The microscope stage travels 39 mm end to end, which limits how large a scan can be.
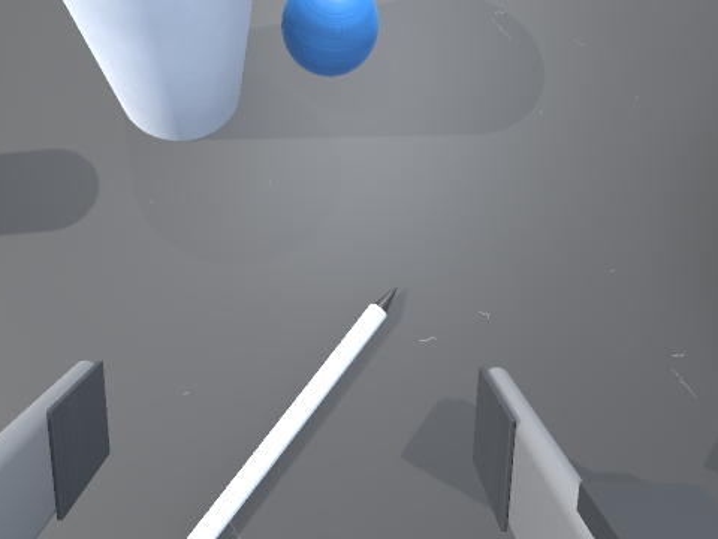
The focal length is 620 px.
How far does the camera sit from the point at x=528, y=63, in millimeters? 285 mm
